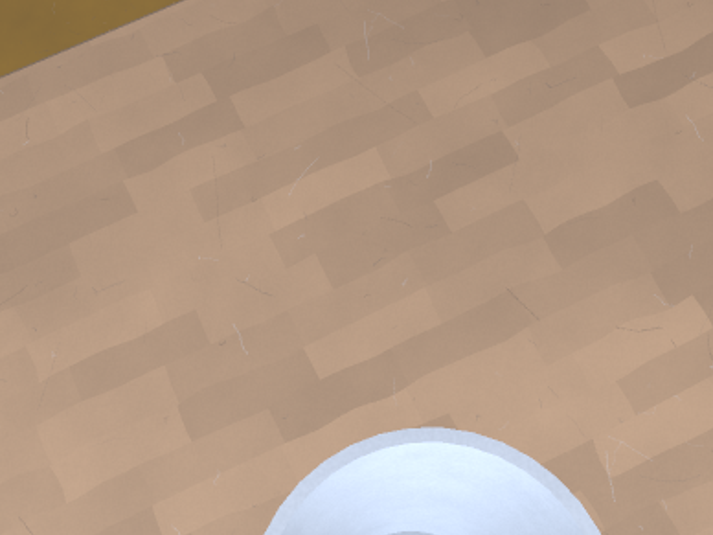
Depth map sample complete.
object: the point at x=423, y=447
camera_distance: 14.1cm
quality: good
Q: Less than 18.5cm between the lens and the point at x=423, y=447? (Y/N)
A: Y
